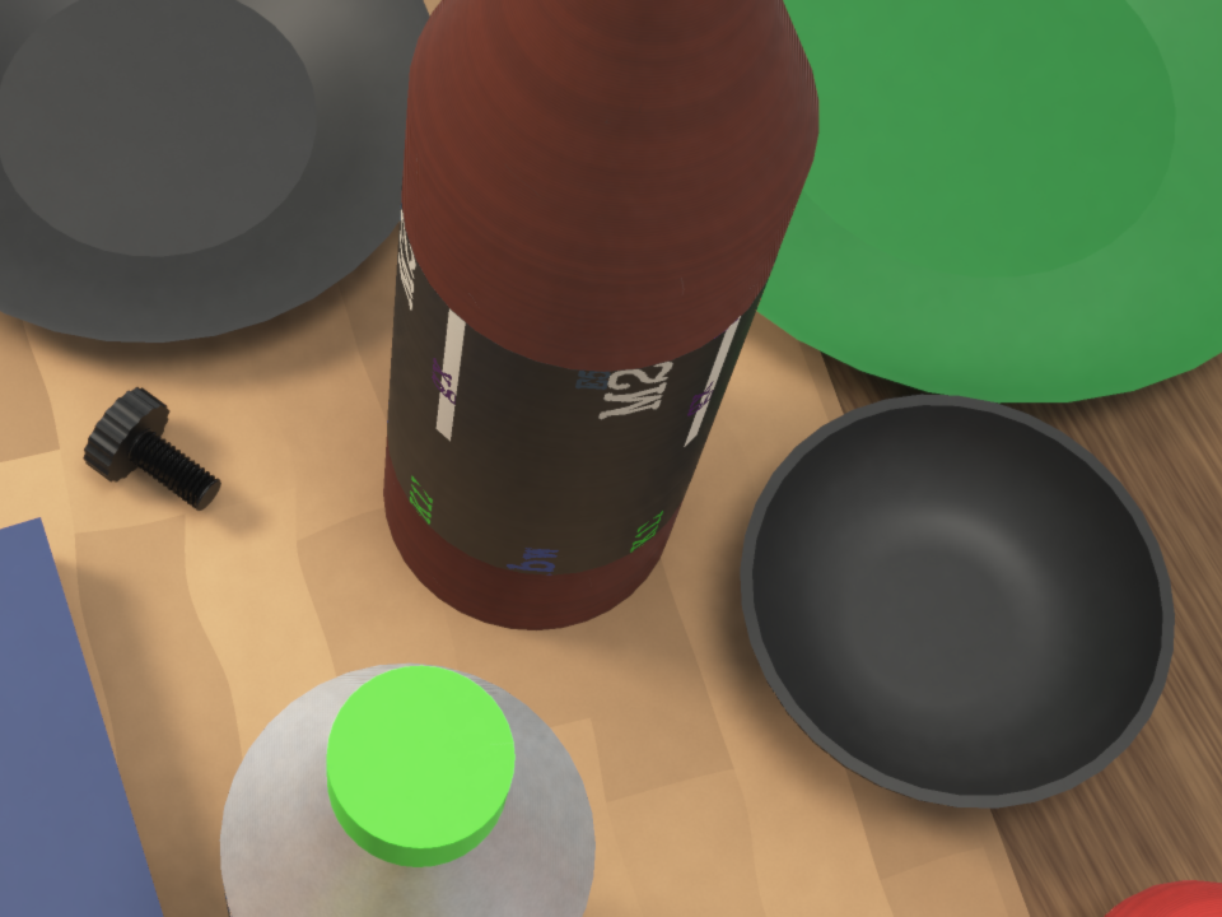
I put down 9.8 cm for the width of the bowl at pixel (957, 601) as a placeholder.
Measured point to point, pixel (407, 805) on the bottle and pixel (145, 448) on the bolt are 22.7 cm apart.
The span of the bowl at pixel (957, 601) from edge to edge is 10.7 cm.
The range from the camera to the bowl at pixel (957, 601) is 56.9 cm.
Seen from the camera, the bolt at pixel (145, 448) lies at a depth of 55.8 cm.
